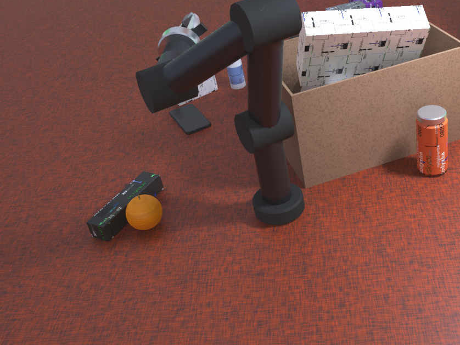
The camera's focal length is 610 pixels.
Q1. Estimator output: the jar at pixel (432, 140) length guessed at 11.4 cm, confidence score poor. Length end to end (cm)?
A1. 14.5 cm.

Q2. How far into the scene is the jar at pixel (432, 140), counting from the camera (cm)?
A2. 118.3 cm.

